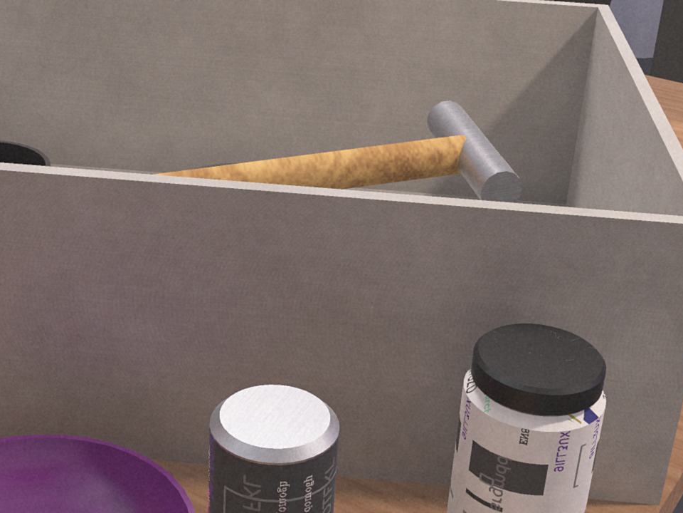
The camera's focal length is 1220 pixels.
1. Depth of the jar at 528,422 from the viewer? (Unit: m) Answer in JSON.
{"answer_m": 0.558}
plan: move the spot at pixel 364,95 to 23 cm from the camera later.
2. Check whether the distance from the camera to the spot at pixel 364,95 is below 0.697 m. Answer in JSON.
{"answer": false}
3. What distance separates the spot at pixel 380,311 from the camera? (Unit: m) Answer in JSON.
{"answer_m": 0.633}
